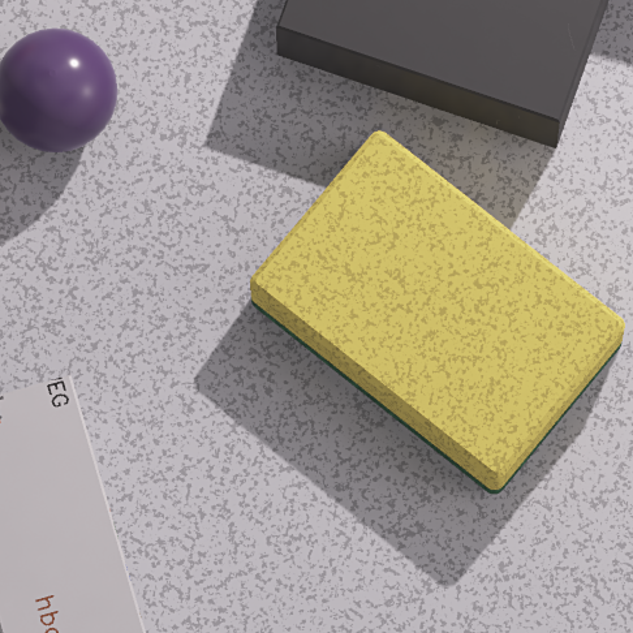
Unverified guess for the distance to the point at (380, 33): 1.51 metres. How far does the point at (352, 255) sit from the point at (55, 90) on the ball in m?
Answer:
0.11 metres
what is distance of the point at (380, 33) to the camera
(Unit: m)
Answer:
1.85 metres
